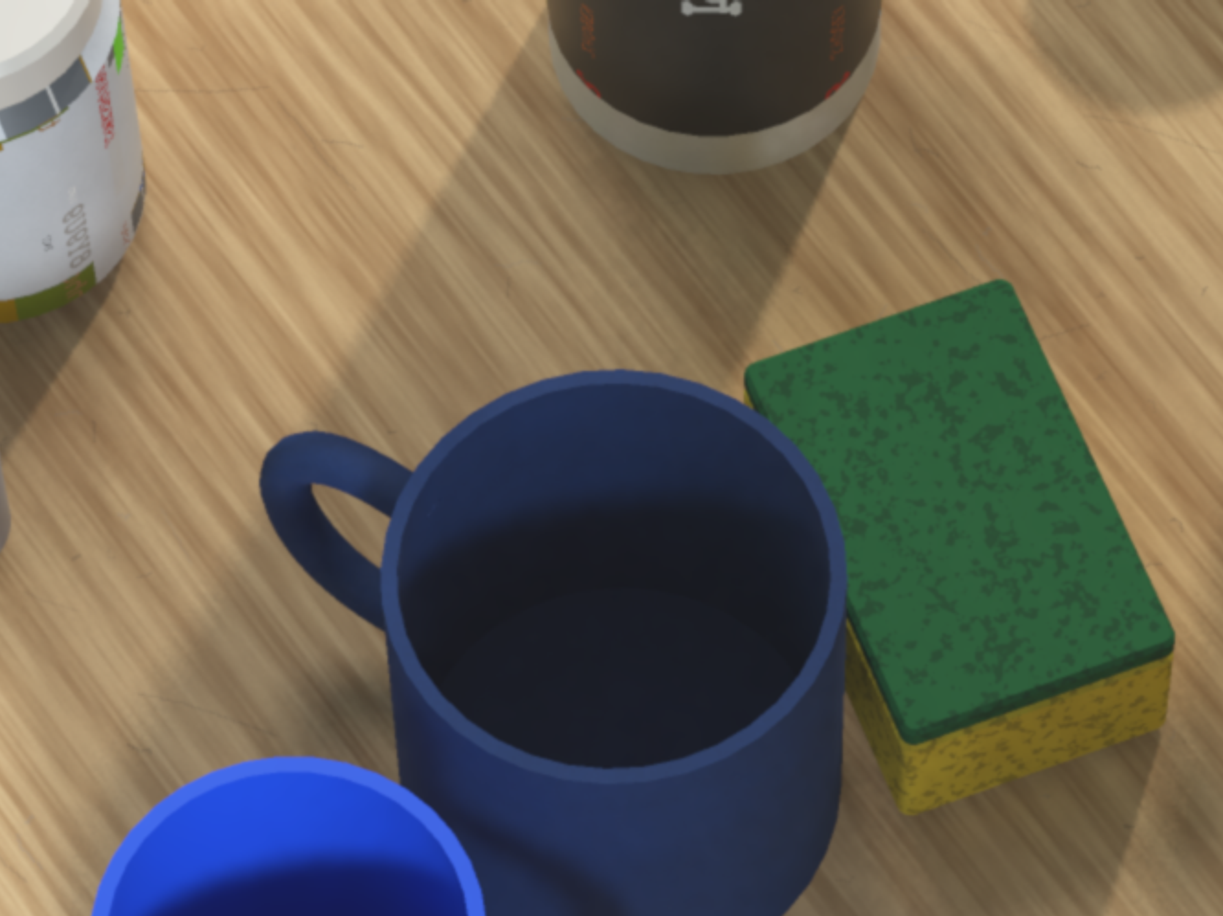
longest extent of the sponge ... 0.1 metres
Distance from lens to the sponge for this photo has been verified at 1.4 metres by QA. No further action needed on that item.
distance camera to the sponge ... 1.4 metres
